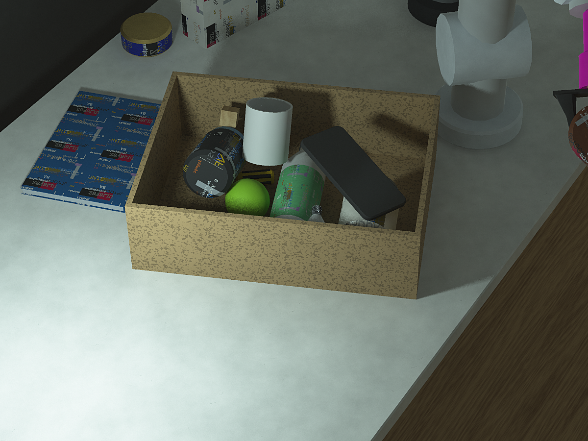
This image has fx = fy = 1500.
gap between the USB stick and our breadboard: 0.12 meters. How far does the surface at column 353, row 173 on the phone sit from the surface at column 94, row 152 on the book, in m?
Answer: 0.43
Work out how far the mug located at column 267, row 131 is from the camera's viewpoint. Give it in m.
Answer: 2.12
